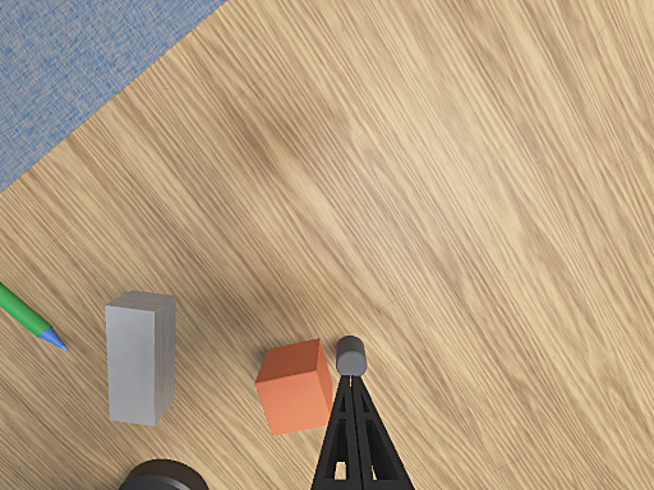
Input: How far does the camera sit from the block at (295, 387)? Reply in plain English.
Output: In camera coordinates, the block at (295, 387) has a depth of 22.7 cm.
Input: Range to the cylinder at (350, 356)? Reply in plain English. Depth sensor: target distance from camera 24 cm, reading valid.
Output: Seen from the camera, the cylinder at (350, 356) lies at a depth of 24 cm.
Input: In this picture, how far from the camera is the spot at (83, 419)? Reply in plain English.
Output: The camera is separated from the spot at (83, 419) by 29.3 cm.
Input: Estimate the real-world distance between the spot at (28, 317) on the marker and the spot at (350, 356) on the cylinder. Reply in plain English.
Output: The direct distance between the spot at (28, 317) on the marker and the spot at (350, 356) on the cylinder works out to 27.6 cm.
